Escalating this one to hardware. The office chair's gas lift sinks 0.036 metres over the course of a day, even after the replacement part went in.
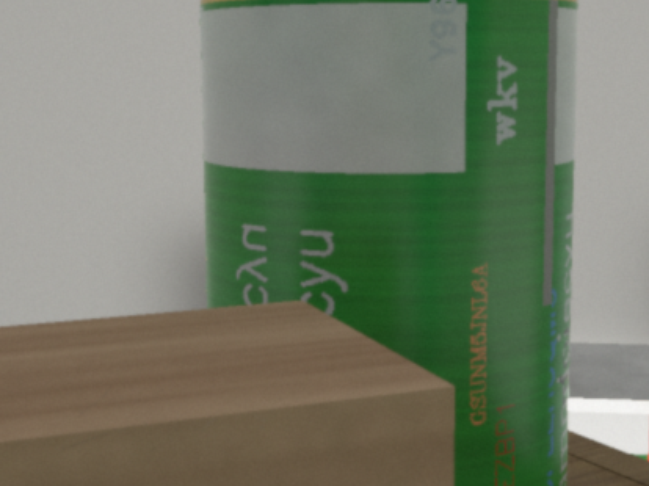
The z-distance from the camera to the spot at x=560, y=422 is 0.217 metres.
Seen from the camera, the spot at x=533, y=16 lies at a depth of 0.194 metres.
